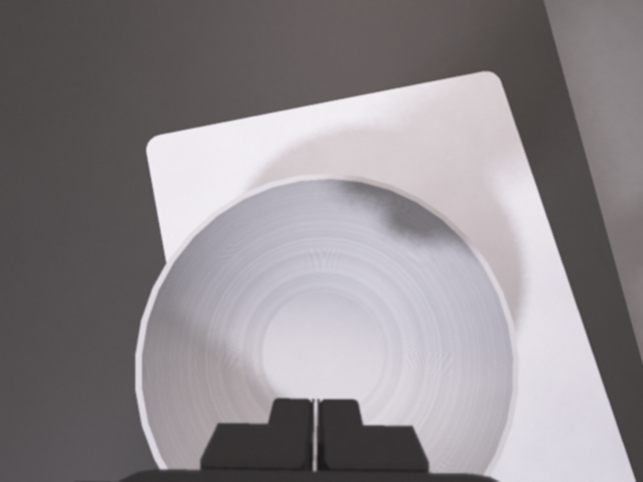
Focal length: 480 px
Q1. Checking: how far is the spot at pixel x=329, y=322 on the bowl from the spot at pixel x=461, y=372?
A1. roughly 9cm

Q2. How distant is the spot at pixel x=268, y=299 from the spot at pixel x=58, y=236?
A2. Close to 15.3cm.

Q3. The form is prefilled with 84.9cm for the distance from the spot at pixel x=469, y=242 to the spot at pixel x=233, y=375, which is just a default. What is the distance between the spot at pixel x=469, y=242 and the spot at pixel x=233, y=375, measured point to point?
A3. They're about 16.8cm apart.

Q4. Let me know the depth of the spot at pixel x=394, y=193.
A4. It's roughly 26.8cm from the lens.

